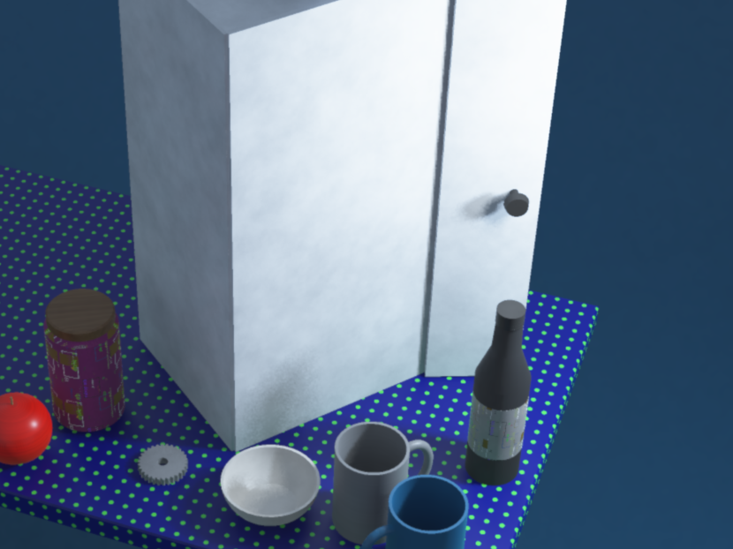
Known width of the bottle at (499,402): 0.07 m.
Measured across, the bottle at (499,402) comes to 0.07 m.
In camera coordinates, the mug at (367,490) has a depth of 2.14 m.
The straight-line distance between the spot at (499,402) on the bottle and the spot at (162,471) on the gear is 0.45 m.
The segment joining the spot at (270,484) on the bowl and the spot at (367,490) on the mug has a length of 0.18 m.
